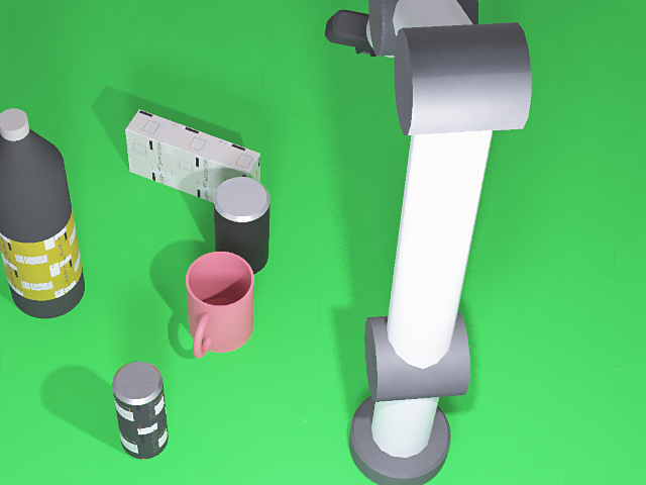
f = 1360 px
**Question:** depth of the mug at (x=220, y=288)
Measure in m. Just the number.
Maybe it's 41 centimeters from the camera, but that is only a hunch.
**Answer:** 1.623

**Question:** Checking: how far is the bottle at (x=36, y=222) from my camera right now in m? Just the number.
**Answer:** 1.463

